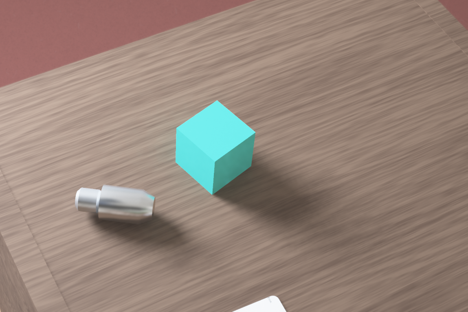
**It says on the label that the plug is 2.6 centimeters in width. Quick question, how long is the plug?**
It's 6 centimeters long.

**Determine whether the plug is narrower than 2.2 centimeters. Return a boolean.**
false

